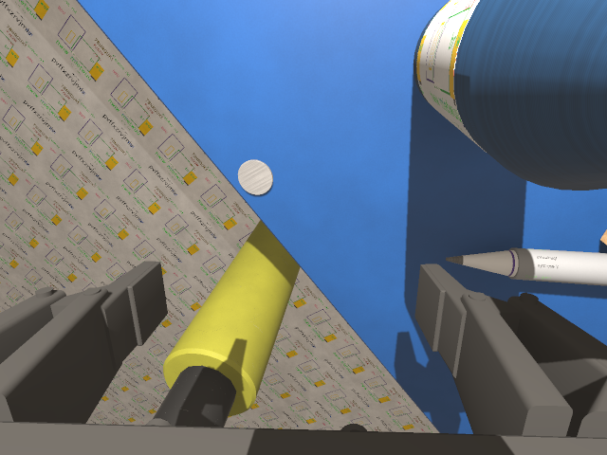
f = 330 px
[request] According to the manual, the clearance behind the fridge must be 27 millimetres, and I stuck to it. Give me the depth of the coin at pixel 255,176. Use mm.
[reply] 212
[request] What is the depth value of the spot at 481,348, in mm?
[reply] 83
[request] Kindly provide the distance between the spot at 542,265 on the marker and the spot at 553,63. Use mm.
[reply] 172
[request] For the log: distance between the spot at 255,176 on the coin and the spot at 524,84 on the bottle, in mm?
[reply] 169
